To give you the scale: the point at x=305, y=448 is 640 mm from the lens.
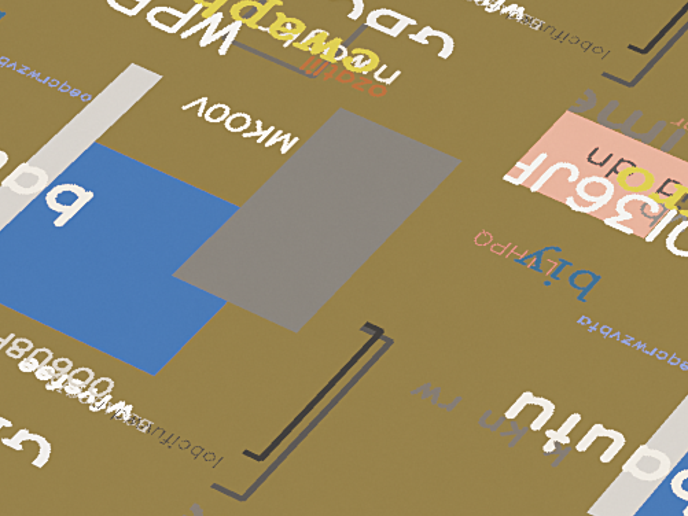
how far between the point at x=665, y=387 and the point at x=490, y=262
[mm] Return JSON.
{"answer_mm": 34}
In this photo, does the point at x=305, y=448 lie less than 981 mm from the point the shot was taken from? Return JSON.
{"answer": true}
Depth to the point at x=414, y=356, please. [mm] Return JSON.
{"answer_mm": 654}
